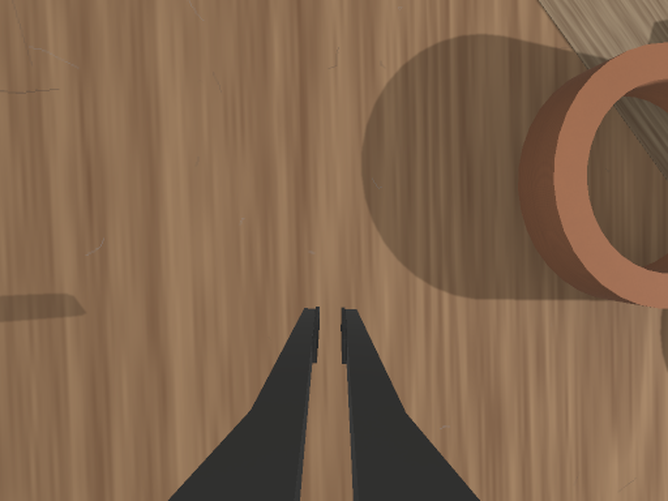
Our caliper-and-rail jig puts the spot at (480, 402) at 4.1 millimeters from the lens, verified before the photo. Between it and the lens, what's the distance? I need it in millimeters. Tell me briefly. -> Roughly 206 millimeters. The 4.1 millimeters figure must have the wrong number or unit.
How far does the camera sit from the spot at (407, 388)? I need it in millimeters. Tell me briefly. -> It's roughly 199 millimeters from the lens.
